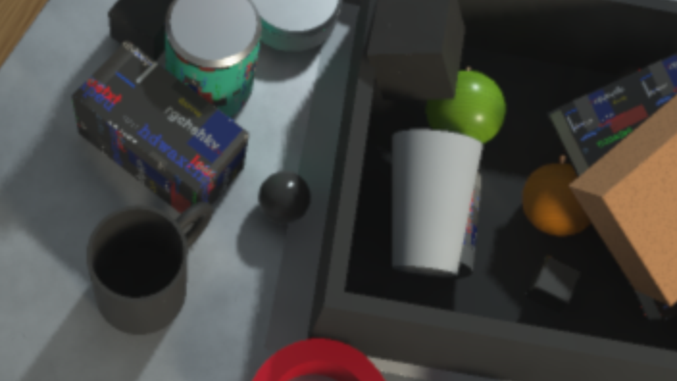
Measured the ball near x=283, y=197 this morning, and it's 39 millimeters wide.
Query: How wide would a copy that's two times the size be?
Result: 78 millimeters
